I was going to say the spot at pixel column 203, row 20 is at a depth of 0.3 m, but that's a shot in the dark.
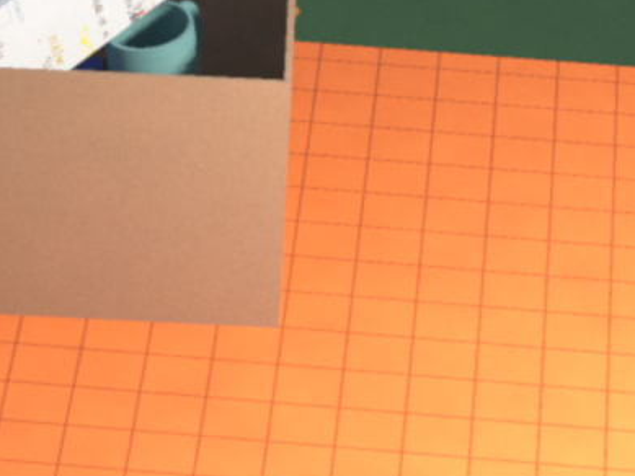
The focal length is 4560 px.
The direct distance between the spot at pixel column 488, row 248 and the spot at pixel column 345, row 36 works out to 1.7 m.
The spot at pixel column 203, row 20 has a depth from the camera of 3.7 m.
